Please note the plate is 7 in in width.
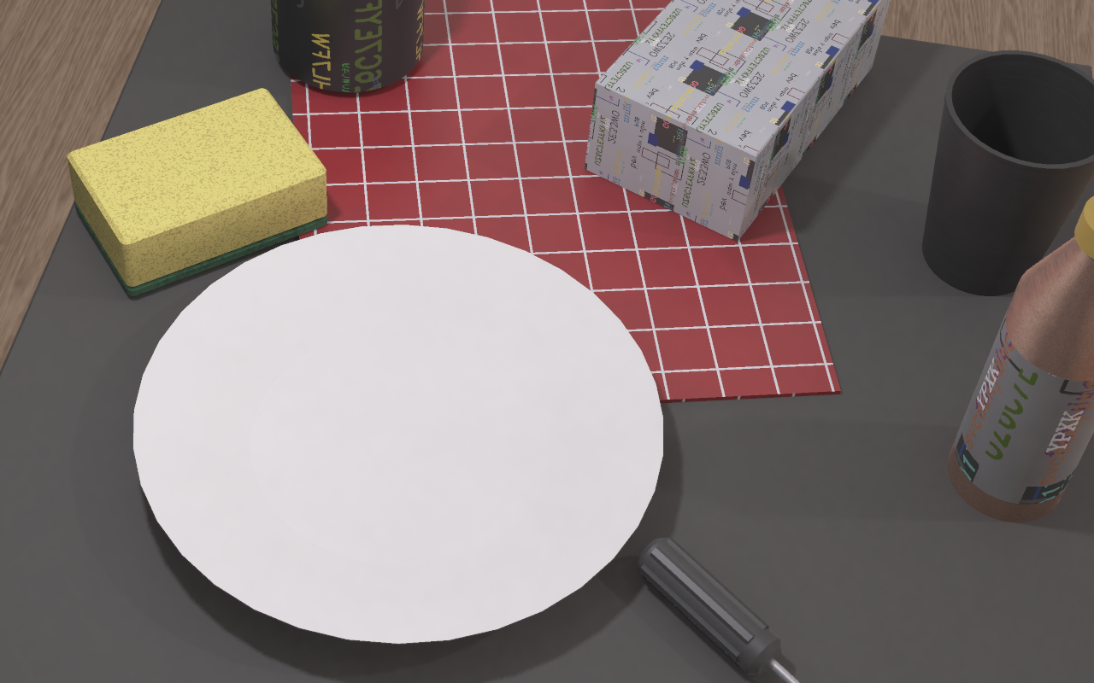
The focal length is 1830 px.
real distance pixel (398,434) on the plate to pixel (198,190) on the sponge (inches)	4.7
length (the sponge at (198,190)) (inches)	3.4
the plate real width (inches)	7
